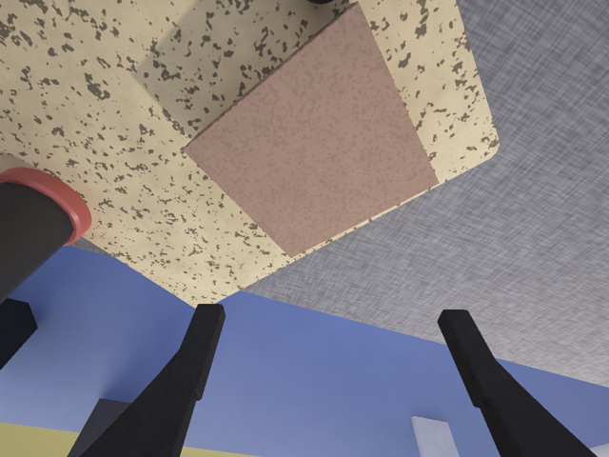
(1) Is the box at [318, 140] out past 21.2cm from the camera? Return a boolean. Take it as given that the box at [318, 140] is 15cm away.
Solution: False
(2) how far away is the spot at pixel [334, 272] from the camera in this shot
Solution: ~25.7cm
